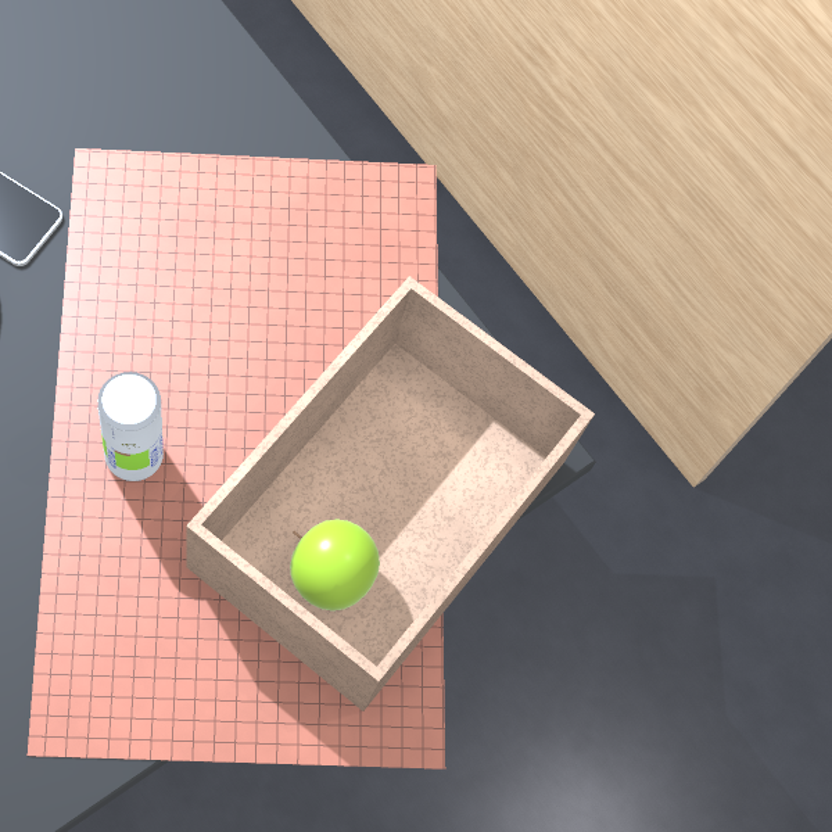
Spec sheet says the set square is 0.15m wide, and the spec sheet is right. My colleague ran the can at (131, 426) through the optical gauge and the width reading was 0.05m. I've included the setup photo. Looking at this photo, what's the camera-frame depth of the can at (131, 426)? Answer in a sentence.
Seen from the camera, the can at (131, 426) lies at a depth of 1.31m.

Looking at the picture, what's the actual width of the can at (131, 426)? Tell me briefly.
The width across the can at (131, 426) works out to 0.05m.

